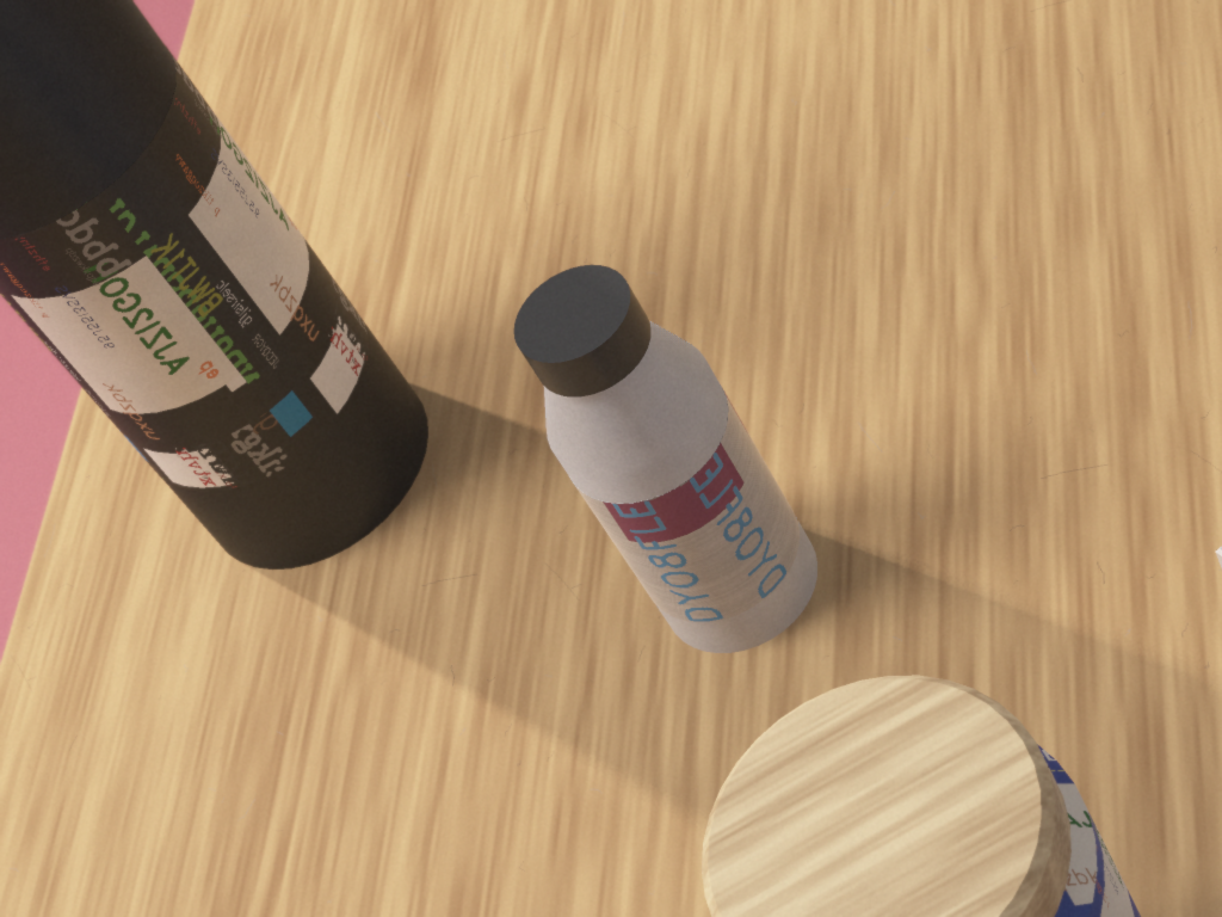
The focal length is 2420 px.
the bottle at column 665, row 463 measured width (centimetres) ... 4.3
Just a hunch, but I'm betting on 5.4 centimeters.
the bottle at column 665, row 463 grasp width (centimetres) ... 4.3
